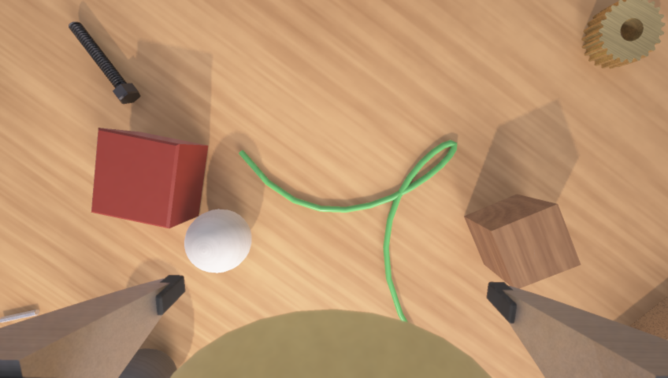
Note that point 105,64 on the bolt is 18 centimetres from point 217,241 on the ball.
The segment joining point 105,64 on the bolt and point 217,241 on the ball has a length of 18 centimetres.
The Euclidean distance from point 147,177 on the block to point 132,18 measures 14.6 centimetres.
